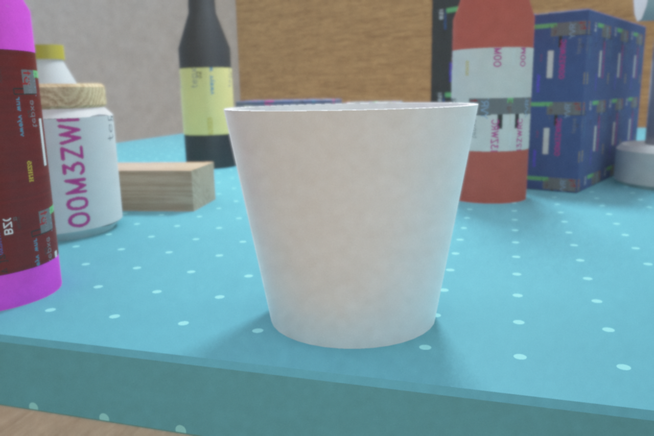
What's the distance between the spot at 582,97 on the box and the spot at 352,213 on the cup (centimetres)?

36.2

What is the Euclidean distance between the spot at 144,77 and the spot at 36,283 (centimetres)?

407.9

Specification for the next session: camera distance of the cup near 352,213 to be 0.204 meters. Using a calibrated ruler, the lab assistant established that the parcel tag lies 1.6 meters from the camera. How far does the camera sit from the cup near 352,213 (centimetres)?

18.9

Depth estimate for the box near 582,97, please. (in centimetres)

47.9

